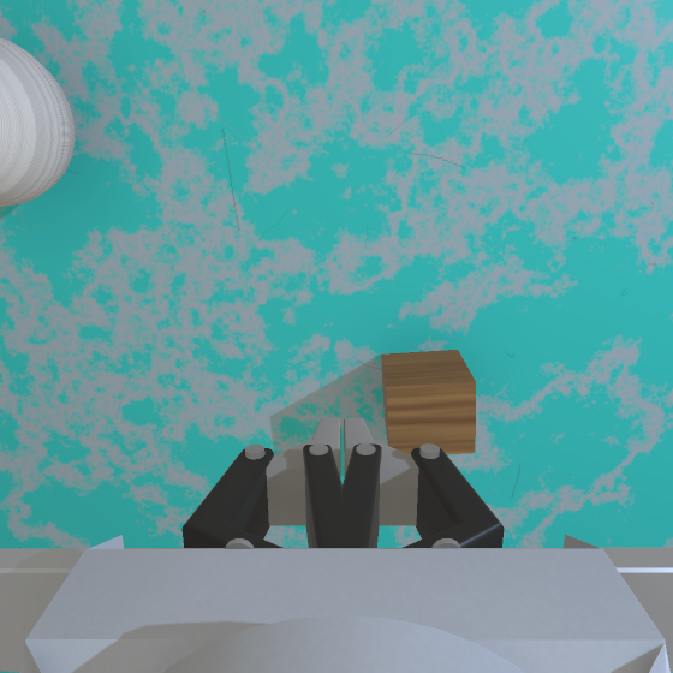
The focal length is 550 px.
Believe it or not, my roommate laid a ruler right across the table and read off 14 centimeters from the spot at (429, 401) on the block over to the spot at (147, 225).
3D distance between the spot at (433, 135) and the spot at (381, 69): 3.2 centimeters.
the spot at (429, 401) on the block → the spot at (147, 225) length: 14 centimeters.
